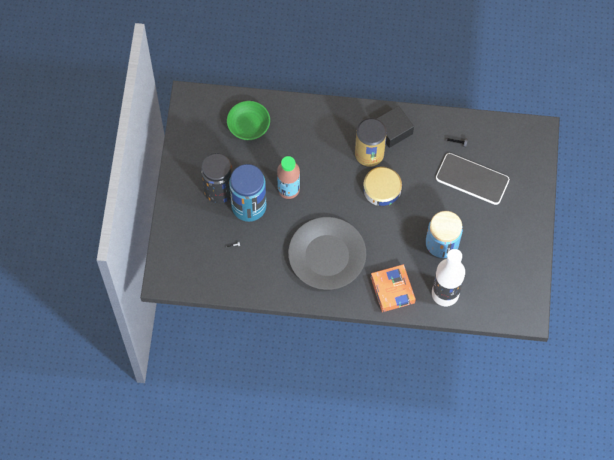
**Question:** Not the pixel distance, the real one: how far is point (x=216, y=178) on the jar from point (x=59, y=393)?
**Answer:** I get 0.93 meters.

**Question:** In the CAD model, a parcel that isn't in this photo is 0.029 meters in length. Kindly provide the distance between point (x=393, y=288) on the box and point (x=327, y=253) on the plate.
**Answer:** Looks like 0.17 meters.

